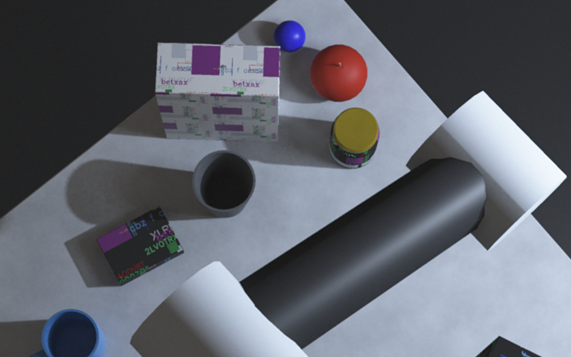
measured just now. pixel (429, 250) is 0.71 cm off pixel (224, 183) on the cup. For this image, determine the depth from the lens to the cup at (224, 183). 2.19 m
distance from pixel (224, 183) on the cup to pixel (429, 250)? Roughly 0.71 m. The 0.71 cm figure must have the wrong number or unit.
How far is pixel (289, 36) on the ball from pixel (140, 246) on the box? 0.34 m
